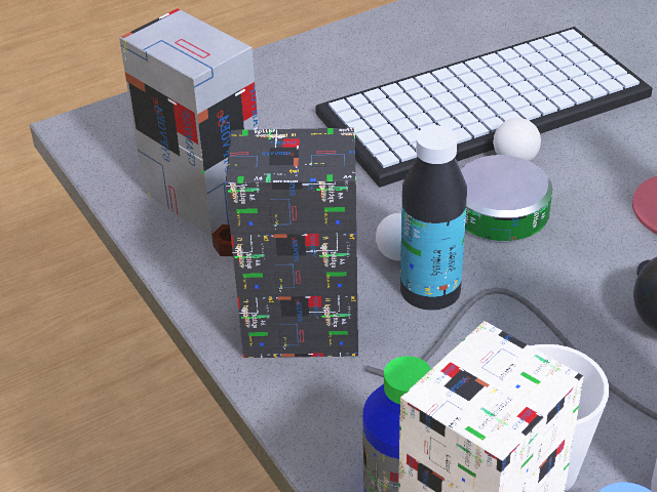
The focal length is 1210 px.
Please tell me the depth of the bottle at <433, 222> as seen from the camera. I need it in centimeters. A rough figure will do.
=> around 91 cm
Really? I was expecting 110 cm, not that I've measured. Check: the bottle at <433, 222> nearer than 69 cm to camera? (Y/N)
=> N
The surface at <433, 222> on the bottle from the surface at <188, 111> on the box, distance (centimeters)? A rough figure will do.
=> around 22 cm
